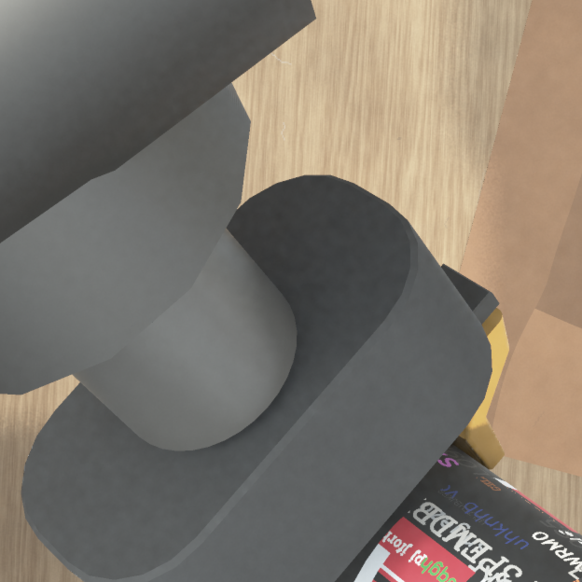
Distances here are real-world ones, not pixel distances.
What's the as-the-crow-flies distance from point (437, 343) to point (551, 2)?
About 33.9 centimetres apart.
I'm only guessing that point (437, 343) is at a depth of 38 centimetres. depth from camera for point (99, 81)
It's 25 centimetres away.
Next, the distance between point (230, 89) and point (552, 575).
About 14.4 centimetres.
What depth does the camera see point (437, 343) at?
Around 37.4 centimetres.
